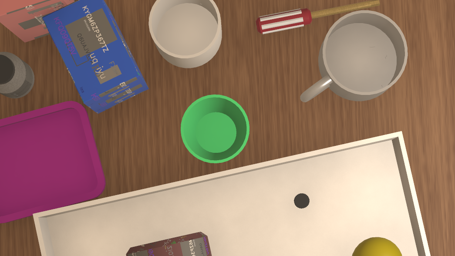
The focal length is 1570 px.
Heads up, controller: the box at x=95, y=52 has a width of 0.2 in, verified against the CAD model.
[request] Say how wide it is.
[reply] About 0.2 feet, going by the photo. Is 0.2 in a typo?
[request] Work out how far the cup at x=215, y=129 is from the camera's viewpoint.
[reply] 5.7 feet
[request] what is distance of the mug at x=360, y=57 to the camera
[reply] 5.7 feet
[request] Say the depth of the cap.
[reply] 5.6 feet
